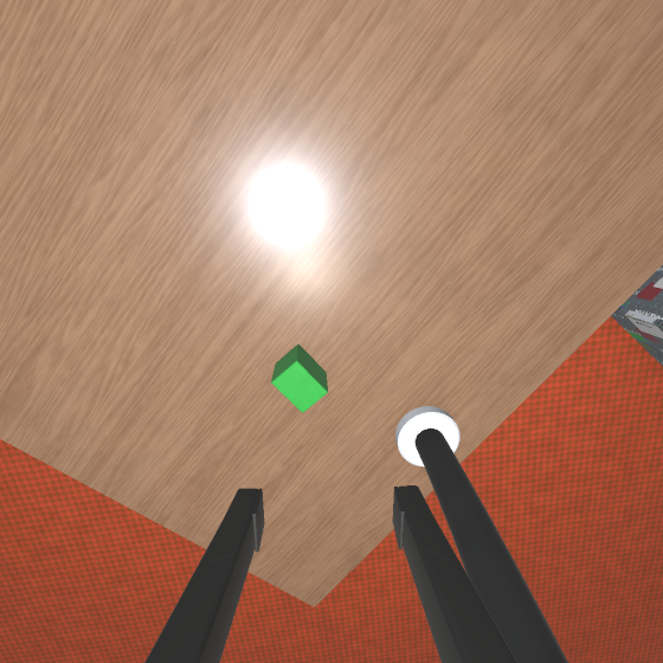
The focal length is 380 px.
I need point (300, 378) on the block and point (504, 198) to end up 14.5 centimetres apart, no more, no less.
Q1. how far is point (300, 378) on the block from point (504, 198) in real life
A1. 33.1 centimetres

